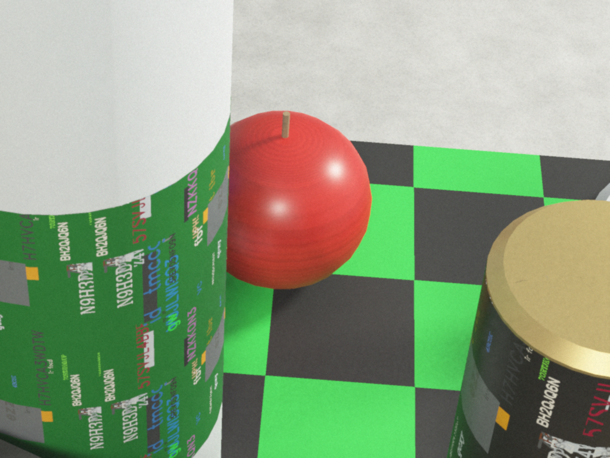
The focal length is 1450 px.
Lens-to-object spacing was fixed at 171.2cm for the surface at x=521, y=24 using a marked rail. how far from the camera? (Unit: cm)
171.2cm
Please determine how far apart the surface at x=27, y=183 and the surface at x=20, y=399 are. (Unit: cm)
7.1cm
